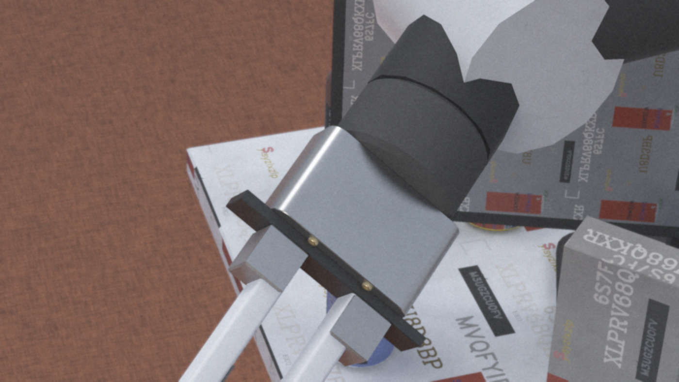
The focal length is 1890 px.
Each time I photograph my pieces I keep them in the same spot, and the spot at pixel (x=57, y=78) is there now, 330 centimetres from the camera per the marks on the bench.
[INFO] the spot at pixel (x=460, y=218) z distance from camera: 144 centimetres
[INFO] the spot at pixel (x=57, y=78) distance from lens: 330 centimetres
